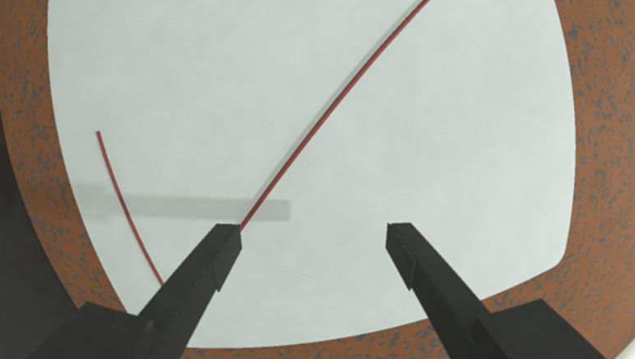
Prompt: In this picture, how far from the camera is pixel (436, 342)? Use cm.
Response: 20

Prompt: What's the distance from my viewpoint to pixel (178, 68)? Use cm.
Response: 14

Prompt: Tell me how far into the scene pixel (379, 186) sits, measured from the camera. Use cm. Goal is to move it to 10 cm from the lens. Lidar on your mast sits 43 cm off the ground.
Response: 16

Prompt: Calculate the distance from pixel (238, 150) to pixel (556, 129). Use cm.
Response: 23

